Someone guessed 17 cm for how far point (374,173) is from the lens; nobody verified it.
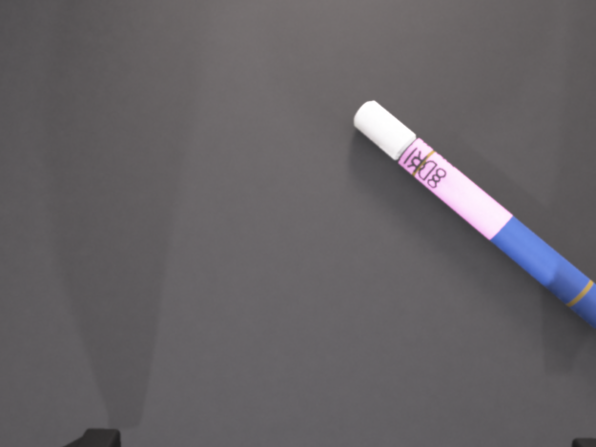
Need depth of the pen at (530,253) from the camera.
14.6 cm
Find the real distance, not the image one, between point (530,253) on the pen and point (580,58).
6.6 cm
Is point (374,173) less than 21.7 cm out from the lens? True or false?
True
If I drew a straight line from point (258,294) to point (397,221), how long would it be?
3.7 cm
